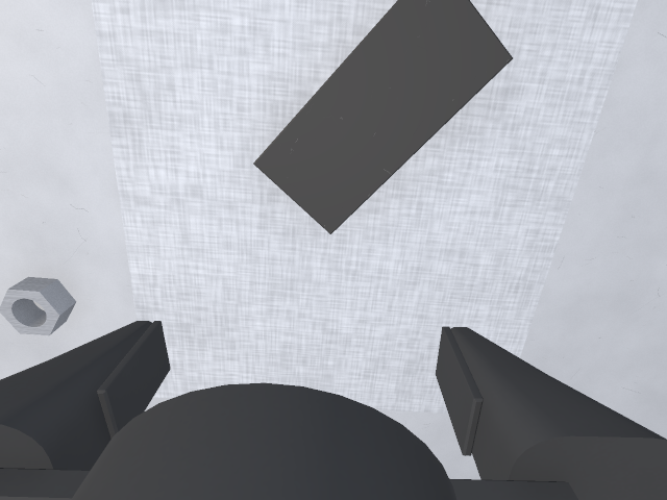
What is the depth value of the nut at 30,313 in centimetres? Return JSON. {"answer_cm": 24.4}
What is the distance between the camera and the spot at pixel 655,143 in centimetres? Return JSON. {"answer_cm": 21.3}
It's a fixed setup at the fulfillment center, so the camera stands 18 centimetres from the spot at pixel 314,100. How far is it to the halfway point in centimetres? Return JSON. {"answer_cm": 9}
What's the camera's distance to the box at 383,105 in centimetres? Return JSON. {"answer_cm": 18.1}
